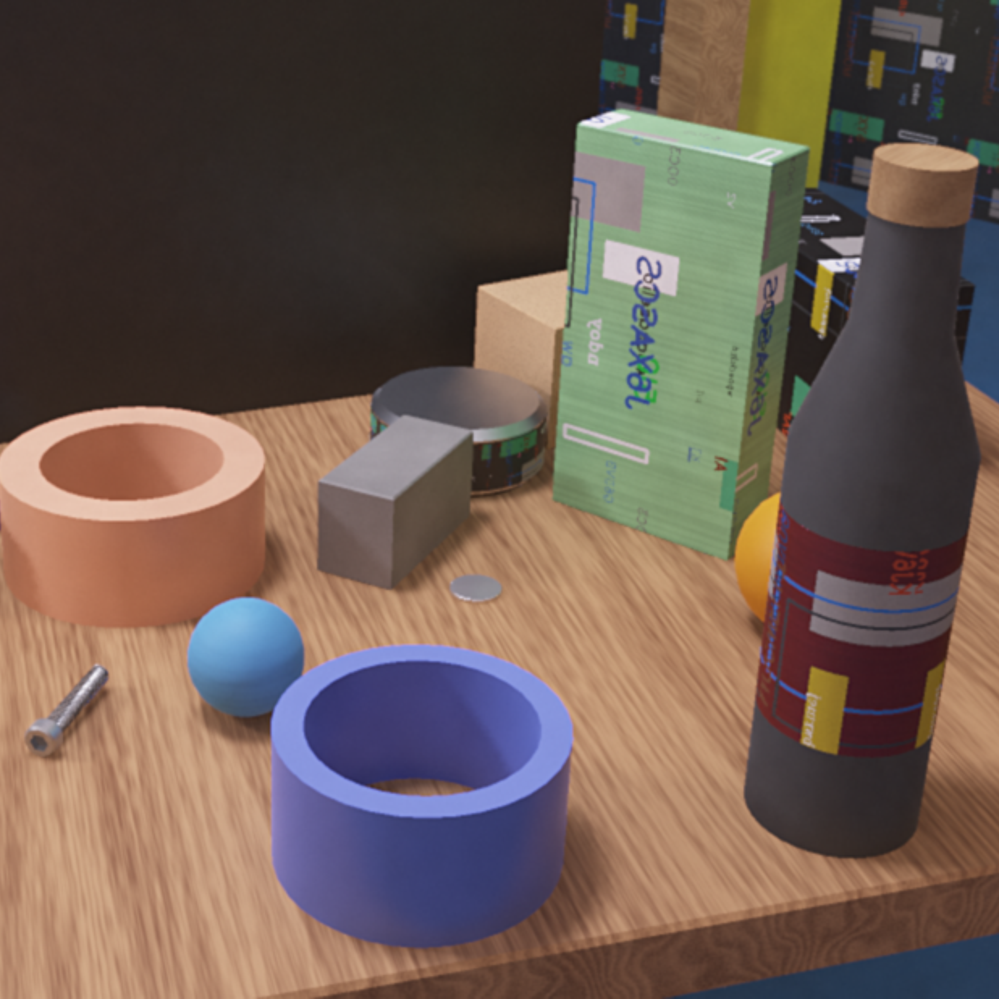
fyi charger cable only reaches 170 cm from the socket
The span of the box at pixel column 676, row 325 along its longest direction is 18.4 cm.
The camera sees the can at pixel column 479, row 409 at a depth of 81.3 cm.
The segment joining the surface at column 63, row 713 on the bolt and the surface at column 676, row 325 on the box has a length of 30 cm.
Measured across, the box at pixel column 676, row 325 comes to 9.8 cm.
